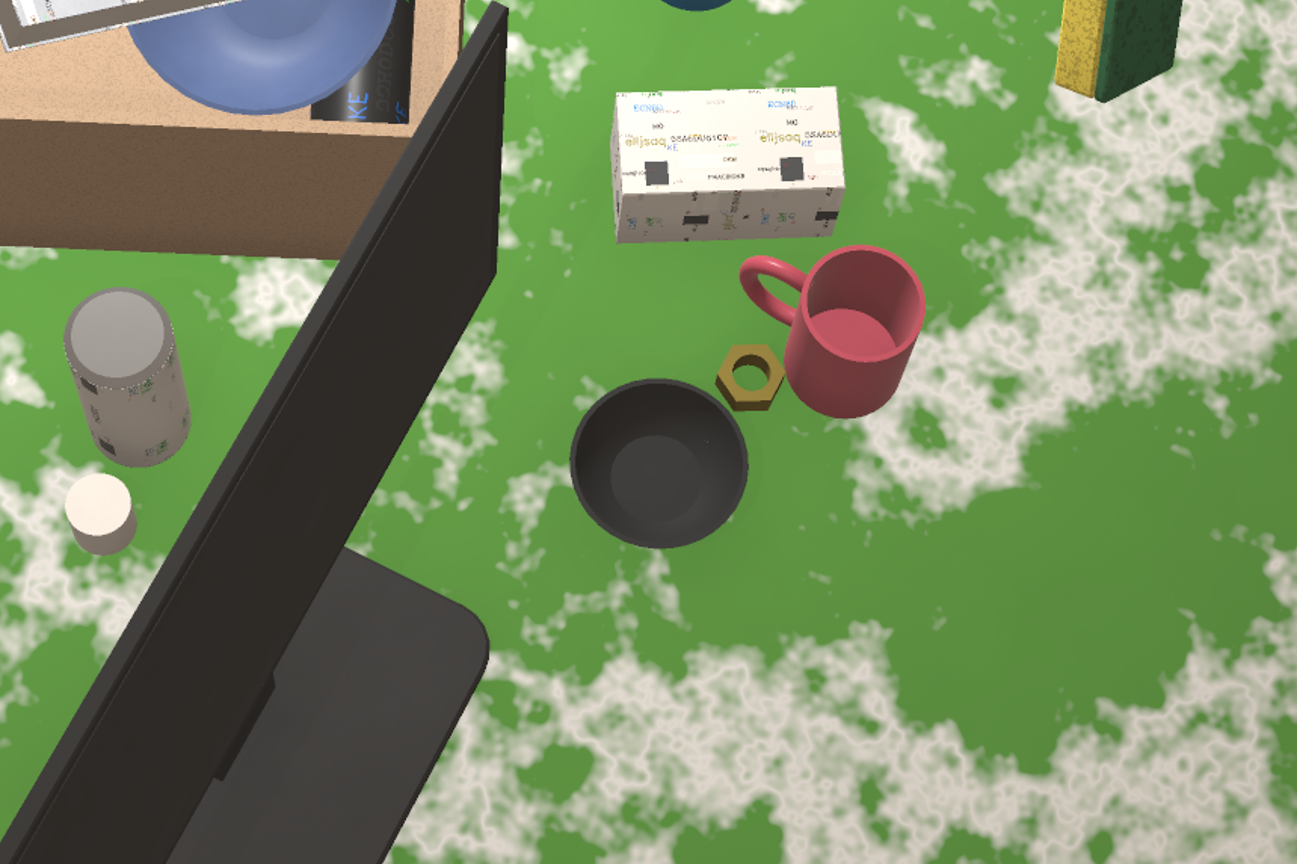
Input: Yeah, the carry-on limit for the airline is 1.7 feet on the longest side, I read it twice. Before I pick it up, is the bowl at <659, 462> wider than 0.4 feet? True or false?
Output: false
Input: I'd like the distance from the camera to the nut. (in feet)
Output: 5.7 feet
